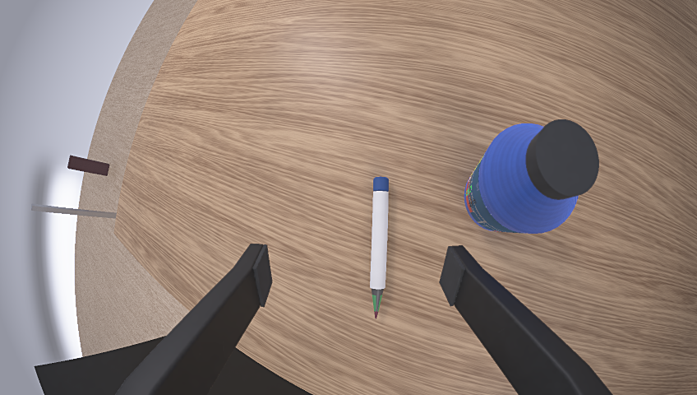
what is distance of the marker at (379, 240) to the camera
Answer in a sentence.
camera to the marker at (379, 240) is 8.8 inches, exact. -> Along the camera's viewing axis, the marker at (379, 240) is 8.8 inches out.
